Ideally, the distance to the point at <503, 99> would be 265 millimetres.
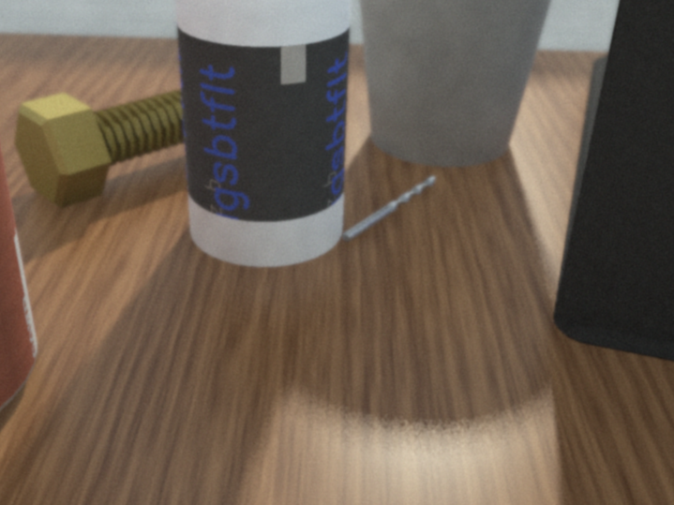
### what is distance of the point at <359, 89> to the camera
381 millimetres

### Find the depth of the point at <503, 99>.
302 millimetres

